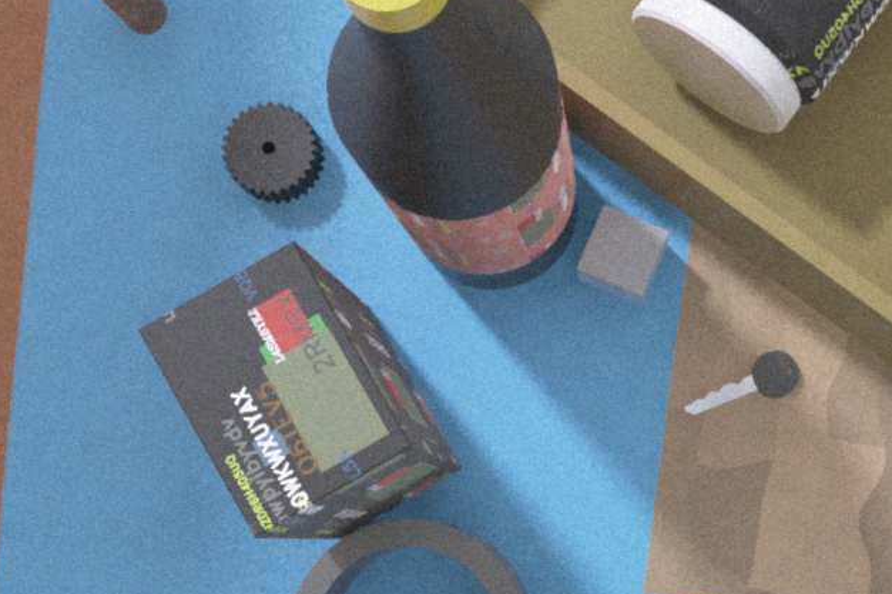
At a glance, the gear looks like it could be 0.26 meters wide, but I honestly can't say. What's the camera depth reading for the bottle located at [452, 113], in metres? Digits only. 0.48
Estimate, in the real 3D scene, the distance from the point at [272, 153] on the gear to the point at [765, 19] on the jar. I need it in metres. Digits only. 0.222
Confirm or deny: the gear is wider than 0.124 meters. no
